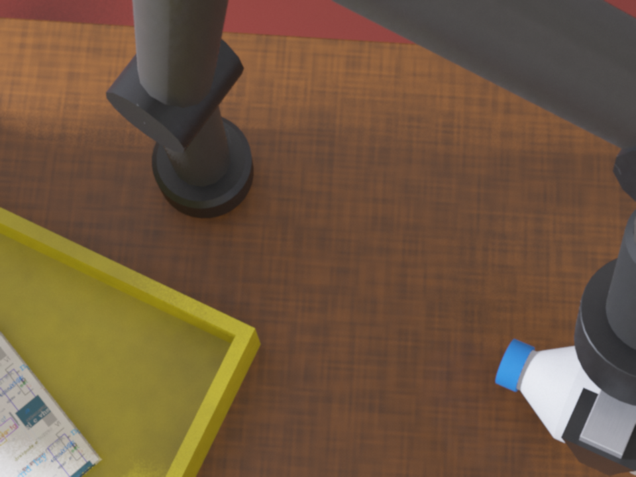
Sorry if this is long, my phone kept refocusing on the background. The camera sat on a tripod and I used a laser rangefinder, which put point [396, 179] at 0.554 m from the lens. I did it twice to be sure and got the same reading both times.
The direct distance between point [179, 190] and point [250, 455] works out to 0.149 m.
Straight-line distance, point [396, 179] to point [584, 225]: 0.111 m.
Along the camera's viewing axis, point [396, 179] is 0.554 m out.
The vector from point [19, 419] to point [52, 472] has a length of 0.034 m.
